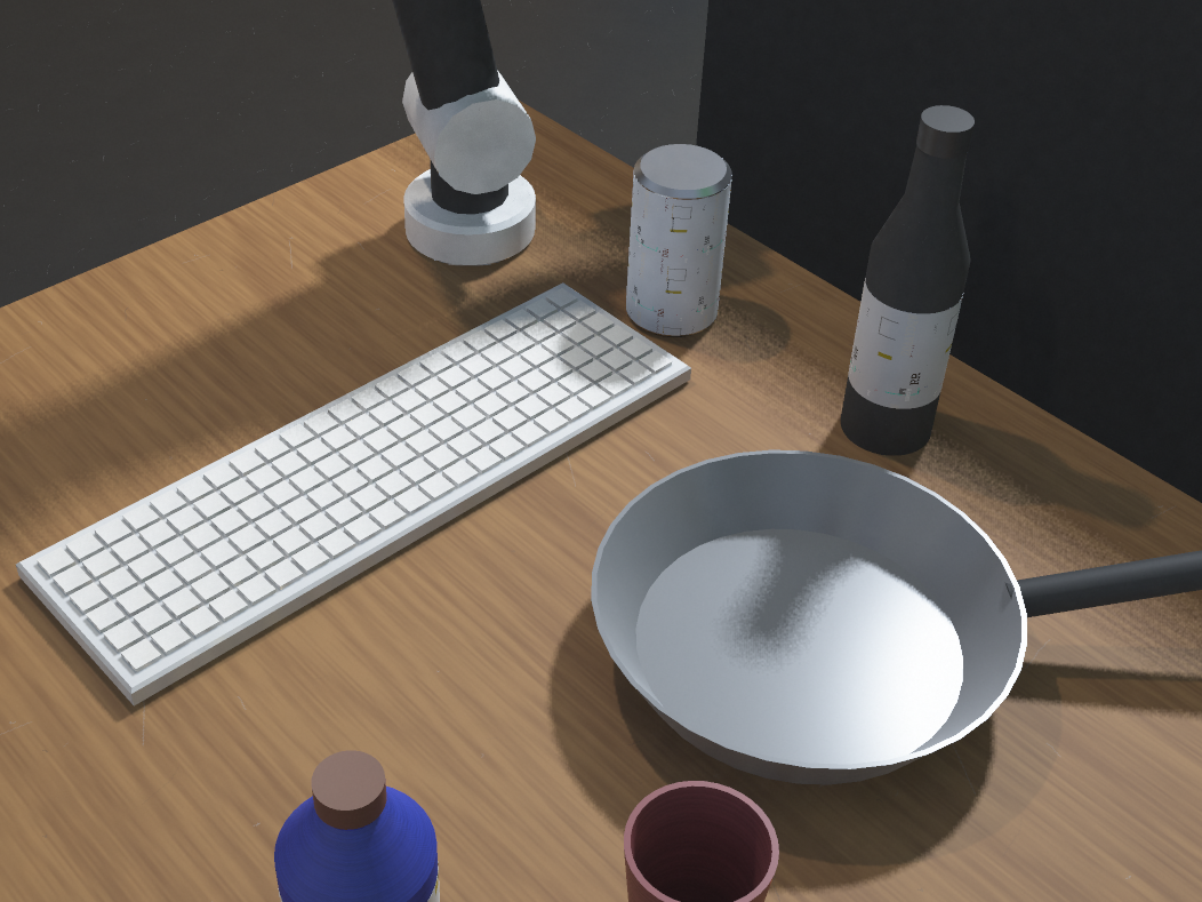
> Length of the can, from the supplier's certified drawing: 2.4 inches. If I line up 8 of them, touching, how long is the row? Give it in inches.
19.2 inches
